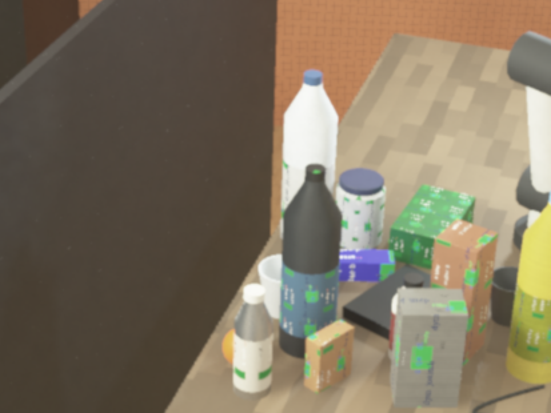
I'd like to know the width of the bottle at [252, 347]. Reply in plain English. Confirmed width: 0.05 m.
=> Edge to edge, the bottle at [252, 347] spans 0.05 m.
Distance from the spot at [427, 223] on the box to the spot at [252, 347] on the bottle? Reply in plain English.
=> The straight-line distance between the spot at [252, 347] on the bottle and the spot at [427, 223] on the box is 0.48 m.
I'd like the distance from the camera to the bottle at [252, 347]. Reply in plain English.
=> The depth of the bottle at [252, 347] is 1.88 m.
